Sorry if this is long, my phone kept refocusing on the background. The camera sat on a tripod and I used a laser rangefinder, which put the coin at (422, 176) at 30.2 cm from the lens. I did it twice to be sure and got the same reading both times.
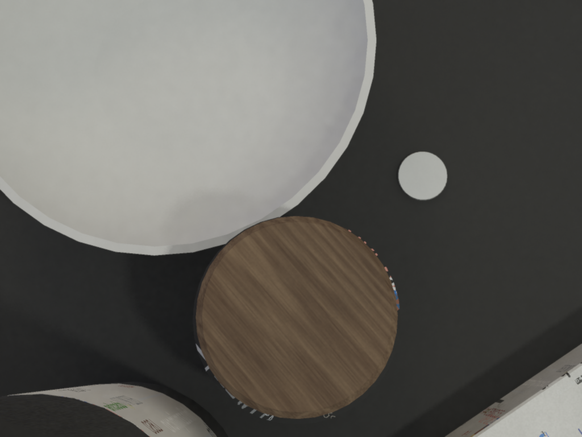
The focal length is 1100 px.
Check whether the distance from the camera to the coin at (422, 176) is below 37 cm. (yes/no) yes
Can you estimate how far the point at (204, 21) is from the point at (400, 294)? The distance from the point at (400, 294) to the point at (204, 21) is 9.3 cm.
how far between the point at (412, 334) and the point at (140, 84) The segment joining the point at (412, 334) and the point at (140, 84) has a length of 10.2 cm.
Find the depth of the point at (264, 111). Along the camera's viewing axis, the point at (264, 111) is 30.2 cm out.
